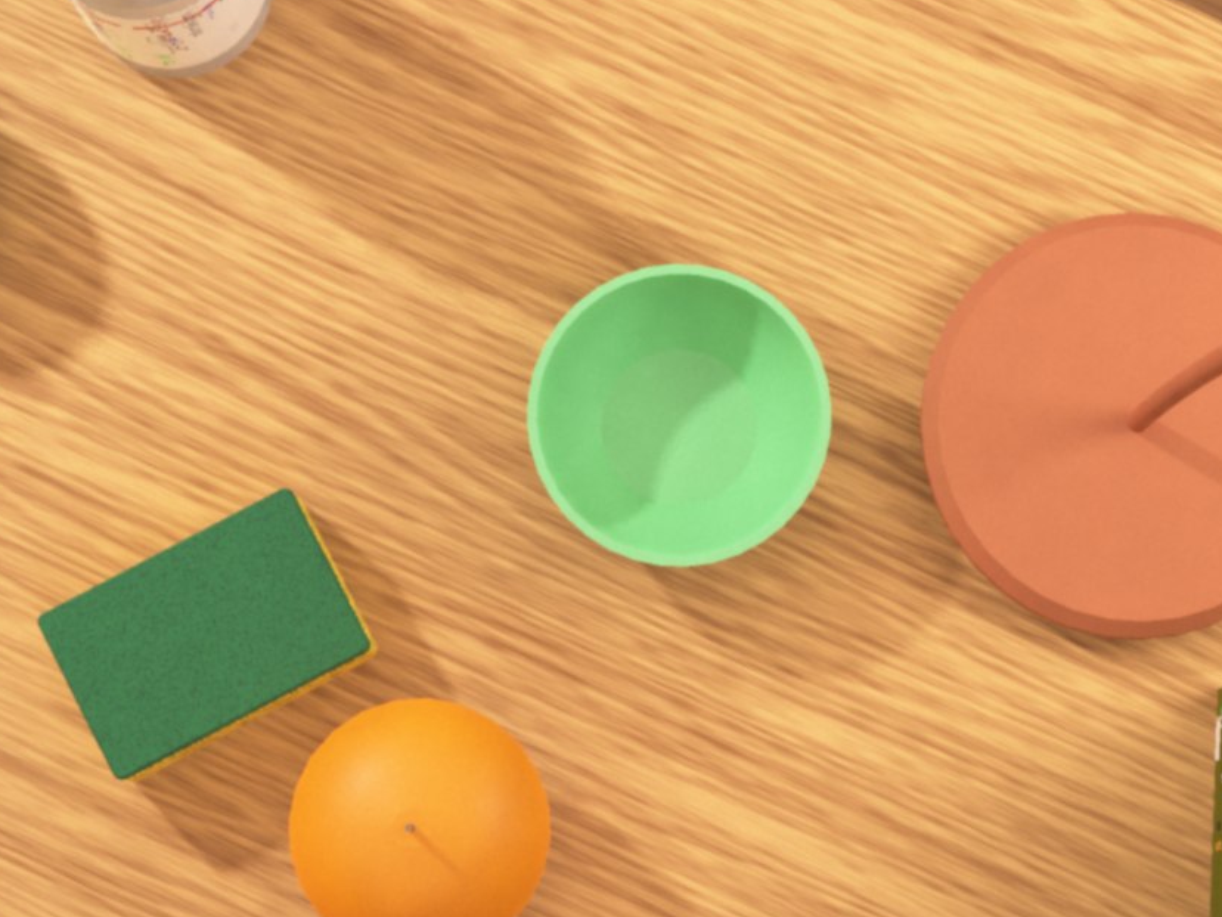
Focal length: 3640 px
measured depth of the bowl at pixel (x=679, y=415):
118.3 cm
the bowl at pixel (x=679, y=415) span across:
9.5 cm
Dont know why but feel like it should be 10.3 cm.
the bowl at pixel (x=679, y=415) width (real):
9.5 cm
